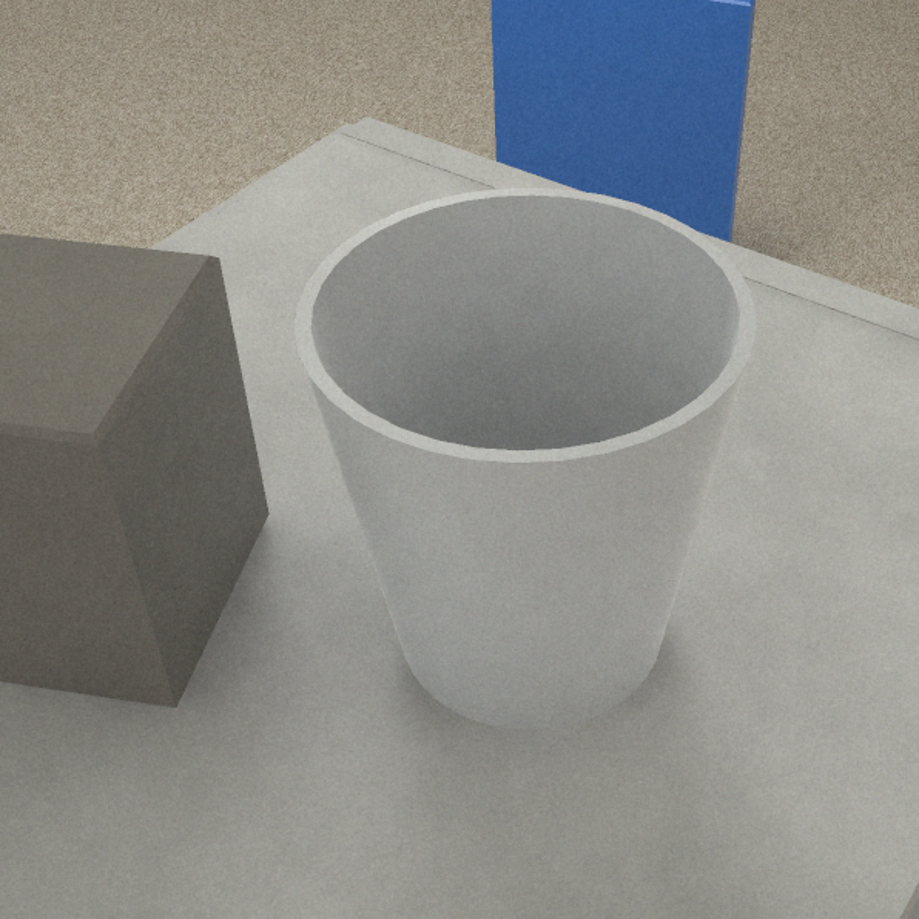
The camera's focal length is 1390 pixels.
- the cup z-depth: 12.3 inches
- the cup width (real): 3.1 inches
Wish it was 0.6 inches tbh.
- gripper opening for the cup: 3.1 inches
